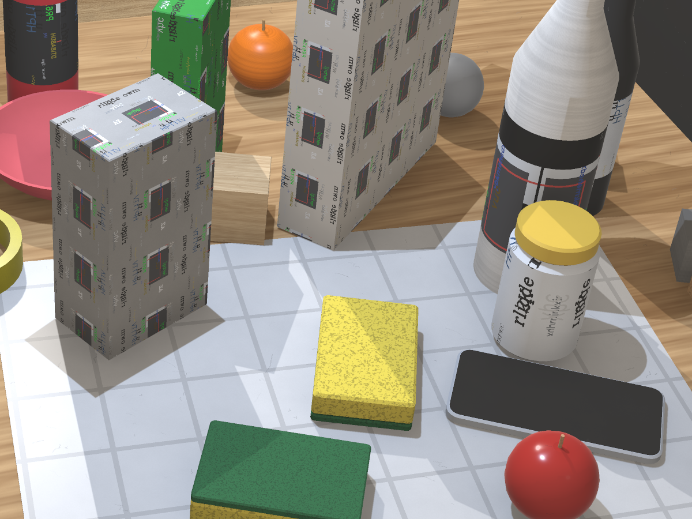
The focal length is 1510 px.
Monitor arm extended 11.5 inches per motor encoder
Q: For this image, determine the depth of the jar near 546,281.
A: 41.4 inches
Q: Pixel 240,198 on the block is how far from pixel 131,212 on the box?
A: 6.6 inches
